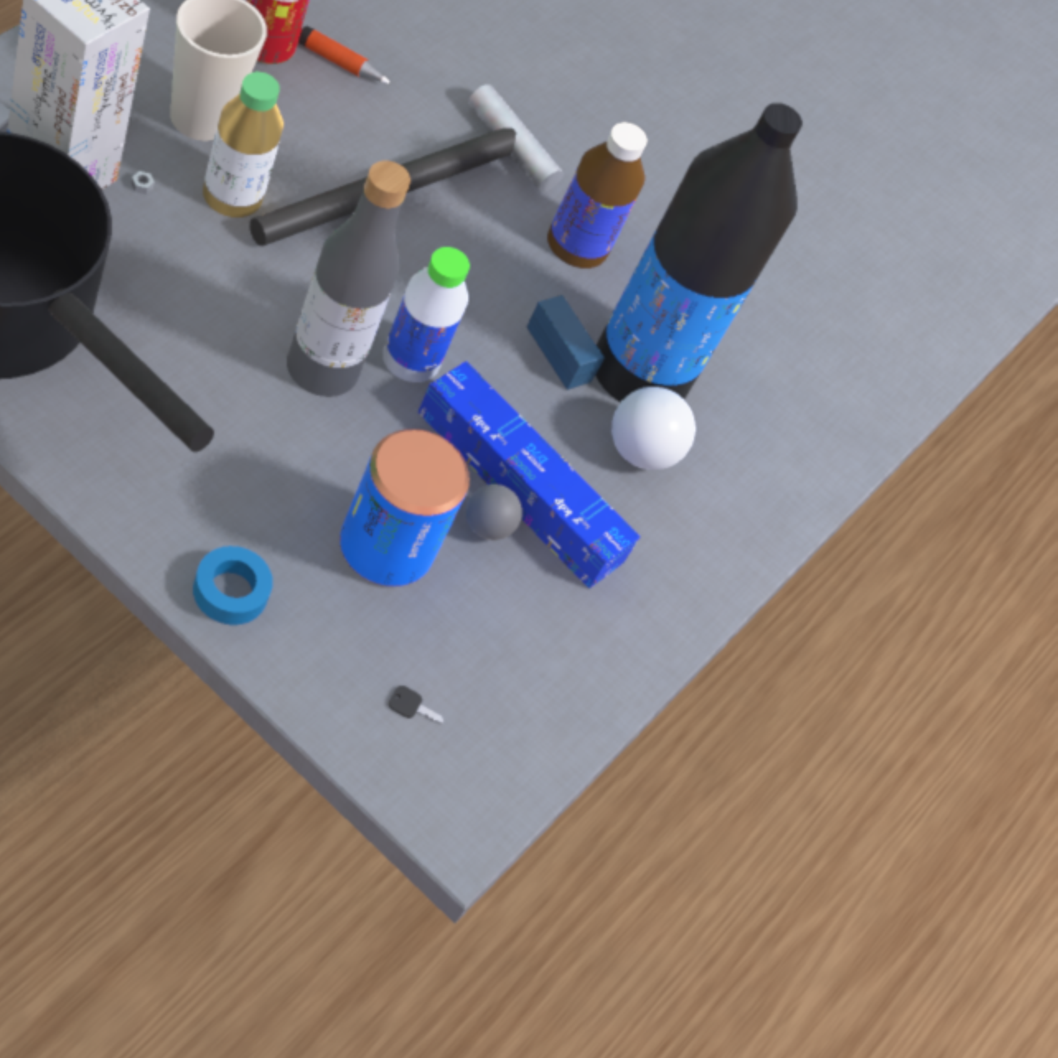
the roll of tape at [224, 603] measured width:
0.05 m.
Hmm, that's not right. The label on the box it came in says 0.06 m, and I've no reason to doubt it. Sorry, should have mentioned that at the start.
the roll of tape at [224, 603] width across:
0.06 m.
